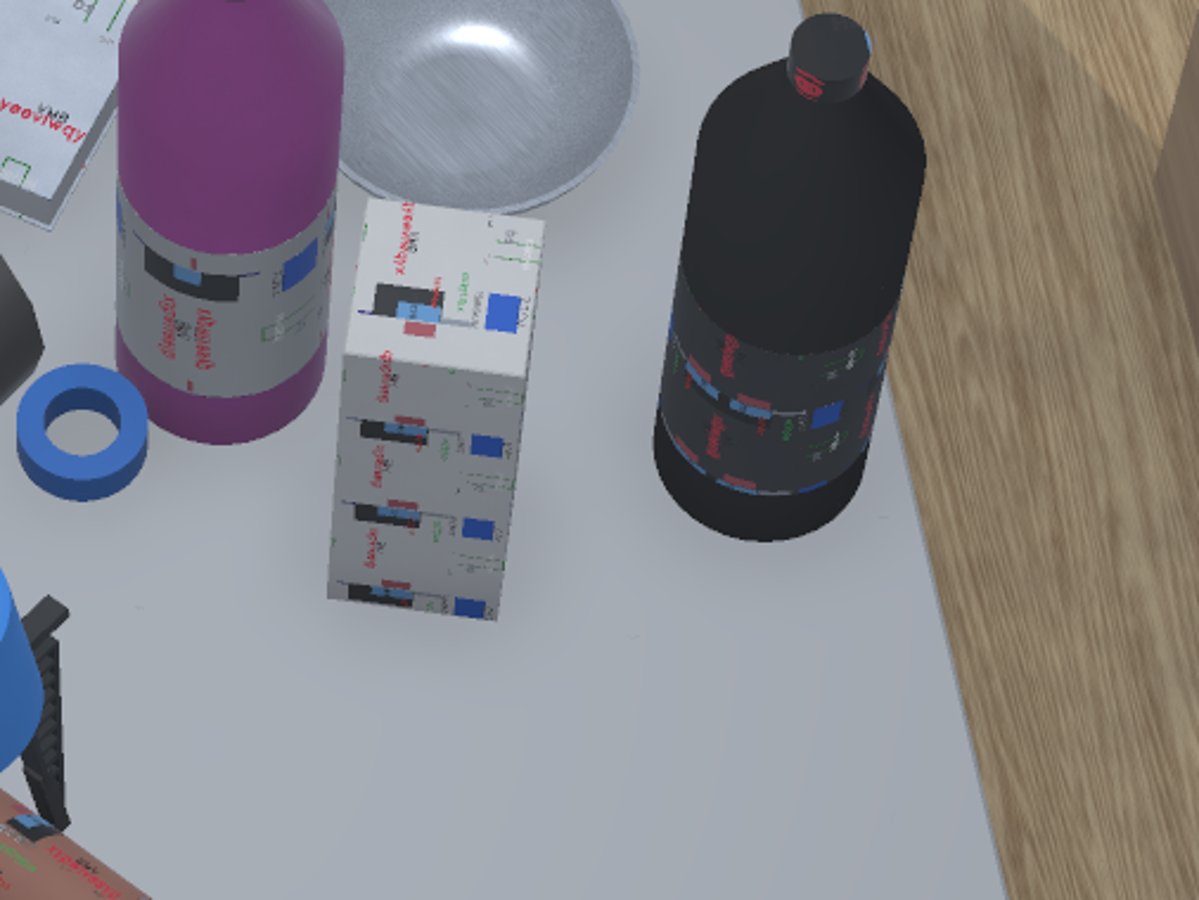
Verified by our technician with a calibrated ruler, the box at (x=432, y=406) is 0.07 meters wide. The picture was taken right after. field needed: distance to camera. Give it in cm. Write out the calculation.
Actual size ≈ 7.0 cm (as stated)
Edge pixels: (340, 398), (522, 419)
Apparent size = √((522 - 340)² + (419 - 398)²) = 183 px
Focal length ≈ 6730 px
Distance from the camera = focal length × actual size / apparent size = 6730 × 7.0 / 183 = 257.4 cm
